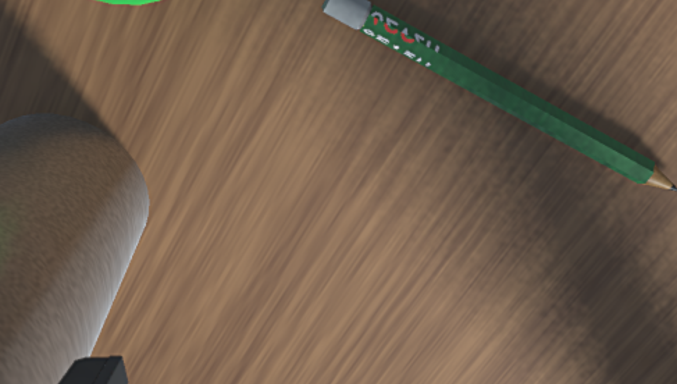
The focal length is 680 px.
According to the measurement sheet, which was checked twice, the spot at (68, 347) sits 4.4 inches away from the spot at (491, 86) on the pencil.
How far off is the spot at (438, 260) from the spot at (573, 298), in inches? 1.7
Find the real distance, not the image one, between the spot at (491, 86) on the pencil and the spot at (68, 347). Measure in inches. 4.4
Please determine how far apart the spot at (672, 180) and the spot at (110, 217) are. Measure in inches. 5.9
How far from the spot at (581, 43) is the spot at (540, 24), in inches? 0.5
